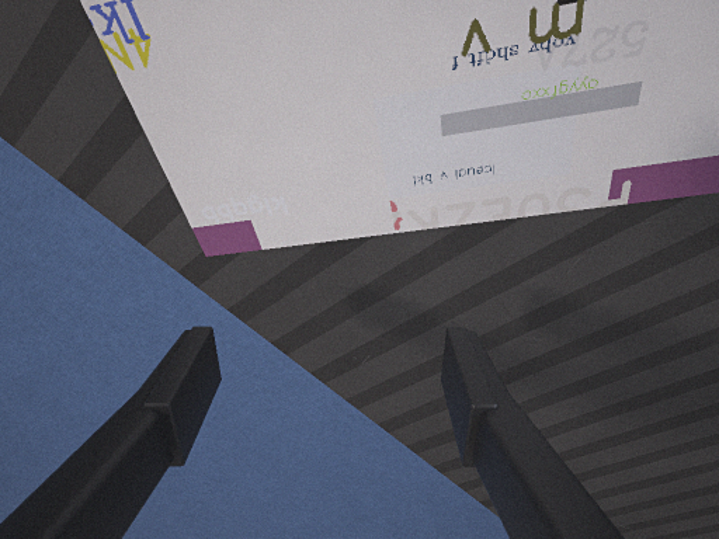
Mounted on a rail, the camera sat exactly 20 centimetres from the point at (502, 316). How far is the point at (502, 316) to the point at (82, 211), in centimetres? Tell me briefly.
Straight line: 100.6 centimeters.
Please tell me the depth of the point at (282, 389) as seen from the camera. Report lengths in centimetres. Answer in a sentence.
The depth is 126.8 centimeters.
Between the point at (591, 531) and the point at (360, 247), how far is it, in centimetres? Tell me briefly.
Straight line: 12.7 centimeters.
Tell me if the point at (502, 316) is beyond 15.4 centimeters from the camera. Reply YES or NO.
YES
